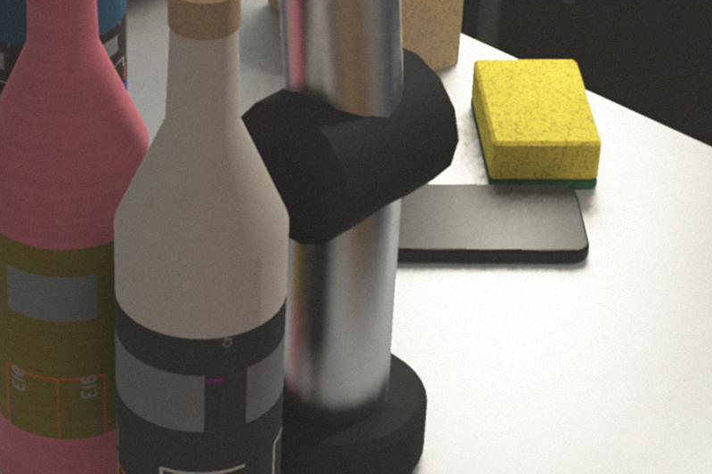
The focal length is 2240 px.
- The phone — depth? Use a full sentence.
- The z-distance from the camera to the phone is 1.298 meters.
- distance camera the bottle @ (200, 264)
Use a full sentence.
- Relative to the camera, the bottle @ (200, 264) sits at a depth of 0.94 meters.
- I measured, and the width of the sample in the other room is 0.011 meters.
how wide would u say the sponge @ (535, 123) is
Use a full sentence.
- The physical width of the sponge @ (535, 123) comes out to 0.074 meters.
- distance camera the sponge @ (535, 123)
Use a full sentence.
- In camera coordinates, the sponge @ (535, 123) has a depth of 1.348 meters.
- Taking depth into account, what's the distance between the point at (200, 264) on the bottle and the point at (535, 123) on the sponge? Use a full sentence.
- The distance from the point at (200, 264) on the bottle to the point at (535, 123) on the sponge is 0.449 meters.
